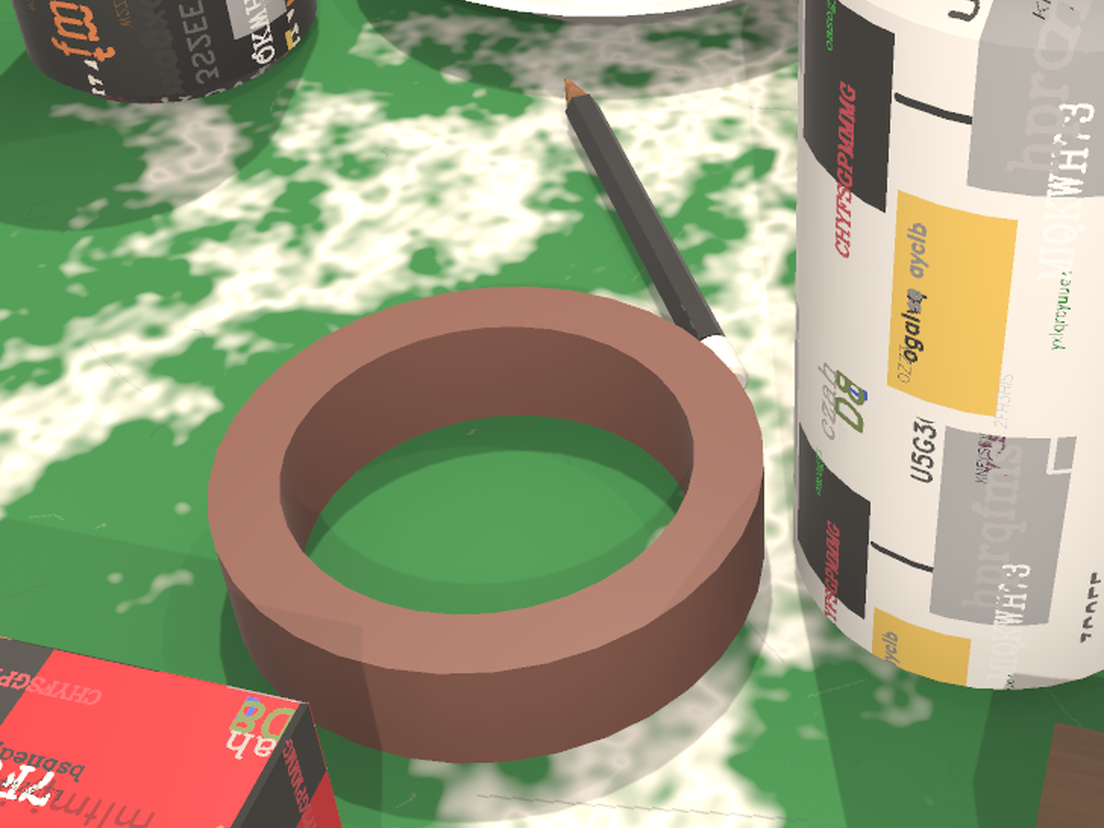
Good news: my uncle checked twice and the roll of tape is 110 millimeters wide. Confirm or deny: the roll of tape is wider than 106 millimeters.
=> yes
